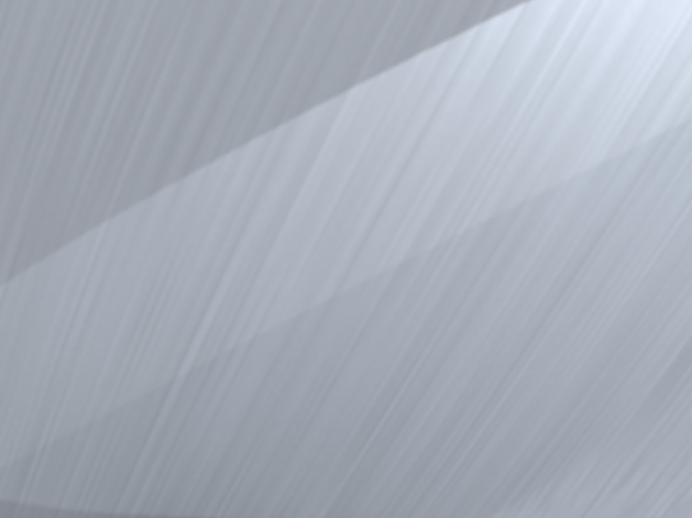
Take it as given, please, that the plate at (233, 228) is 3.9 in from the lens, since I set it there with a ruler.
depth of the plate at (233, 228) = 3.9 in
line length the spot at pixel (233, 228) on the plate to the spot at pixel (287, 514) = 1.5 in
